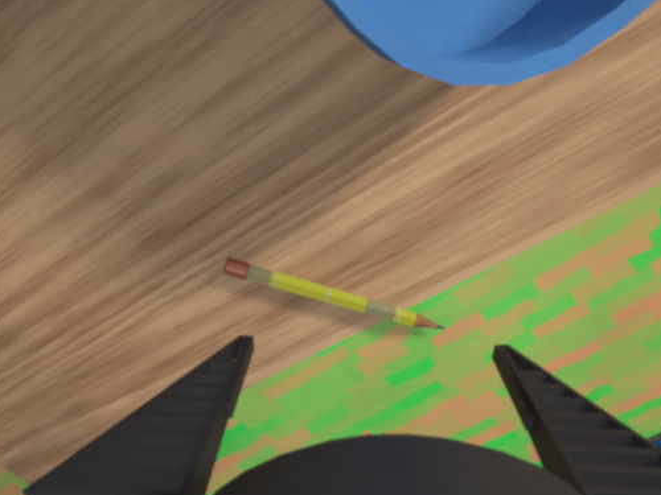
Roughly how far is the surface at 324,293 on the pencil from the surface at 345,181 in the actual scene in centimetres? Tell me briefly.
About 5.4 centimeters apart.

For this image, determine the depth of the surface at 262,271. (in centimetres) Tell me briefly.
Close to 20.1 centimeters.

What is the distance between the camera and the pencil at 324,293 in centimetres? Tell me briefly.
Somewhere near 20.3 centimeters.

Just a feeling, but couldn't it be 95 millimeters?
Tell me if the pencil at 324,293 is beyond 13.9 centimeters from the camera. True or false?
True.

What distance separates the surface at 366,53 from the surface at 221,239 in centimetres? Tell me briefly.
10.1 centimeters

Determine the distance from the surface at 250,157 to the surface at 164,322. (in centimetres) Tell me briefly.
They're about 10 centimeters apart.

